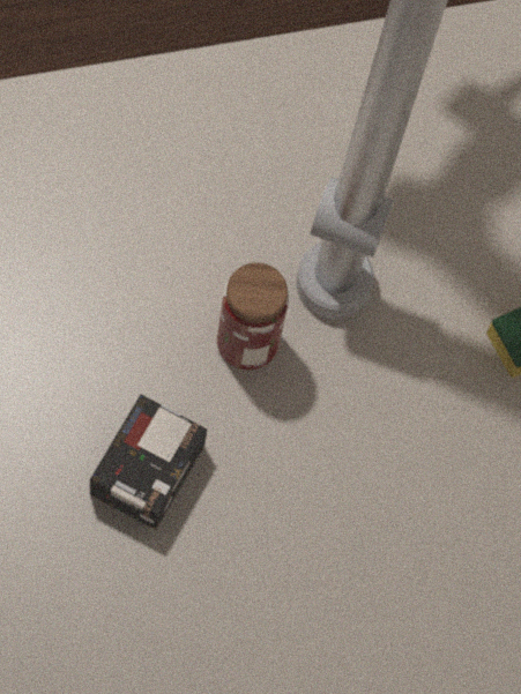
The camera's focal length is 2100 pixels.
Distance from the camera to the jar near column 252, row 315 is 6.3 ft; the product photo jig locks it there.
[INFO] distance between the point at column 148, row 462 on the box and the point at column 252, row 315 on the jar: 0.6 ft
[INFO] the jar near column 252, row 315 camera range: 6.3 ft
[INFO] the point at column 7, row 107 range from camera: 7 ft
